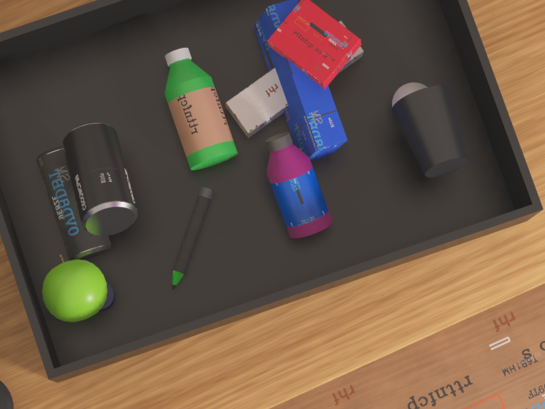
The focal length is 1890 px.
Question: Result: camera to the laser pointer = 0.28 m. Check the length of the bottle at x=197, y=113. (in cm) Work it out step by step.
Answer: Distance from the camera ≈ 226.0 cm
Edges: (175, 50), (215, 163)
Size in the image = √((215 - 175)² + (163 - 50)²) = 120 px
True size = distance from the camera · size in the image / focal length = 226.0 · 120 / 1890 = 14.3 cm
